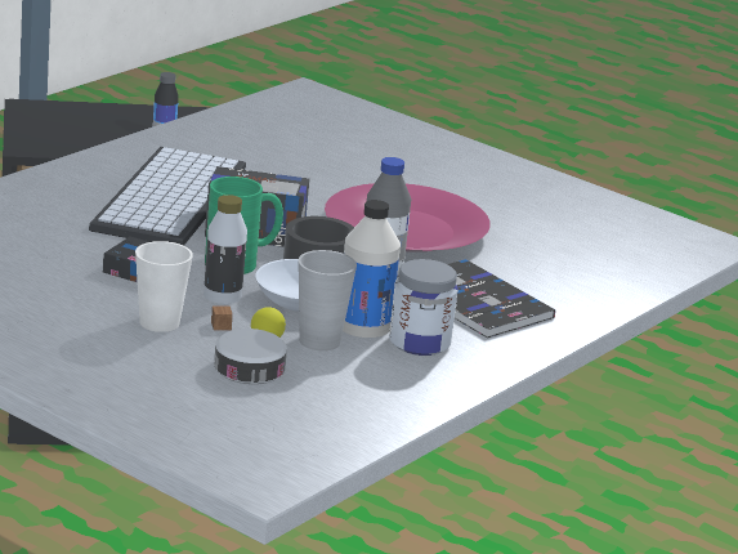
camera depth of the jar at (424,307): 2.74 meters
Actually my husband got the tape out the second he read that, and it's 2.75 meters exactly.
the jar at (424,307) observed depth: 2.75 meters
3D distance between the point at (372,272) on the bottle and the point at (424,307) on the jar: 0.08 meters
